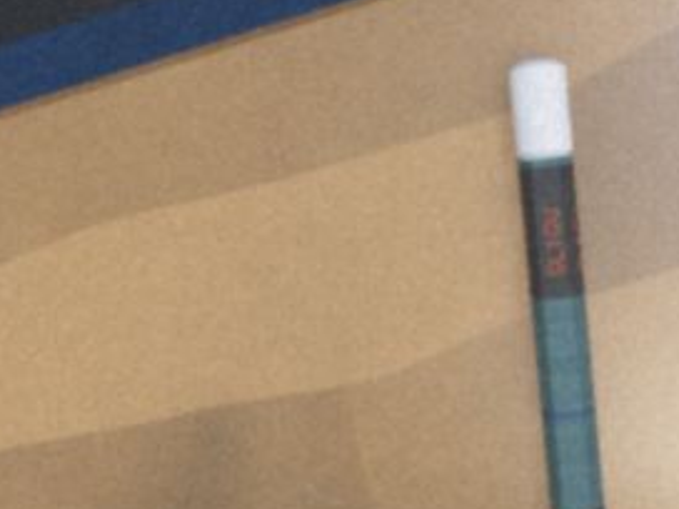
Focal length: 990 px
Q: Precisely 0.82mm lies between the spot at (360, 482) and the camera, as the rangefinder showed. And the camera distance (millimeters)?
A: About 167mm, going by the photo. Is 0.82mm a typo?
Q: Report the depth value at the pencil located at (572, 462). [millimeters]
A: About 150mm
